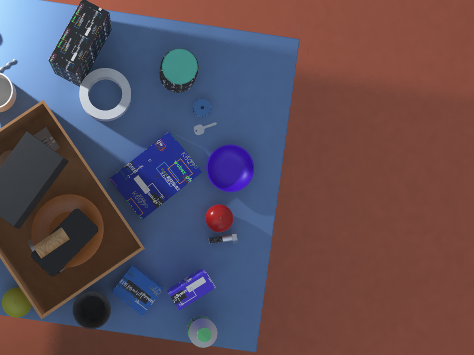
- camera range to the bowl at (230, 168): 2.68 meters.
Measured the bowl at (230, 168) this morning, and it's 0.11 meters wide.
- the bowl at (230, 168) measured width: 0.11 meters.
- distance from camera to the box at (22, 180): 2.6 meters.
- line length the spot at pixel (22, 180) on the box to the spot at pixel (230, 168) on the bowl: 0.5 meters.
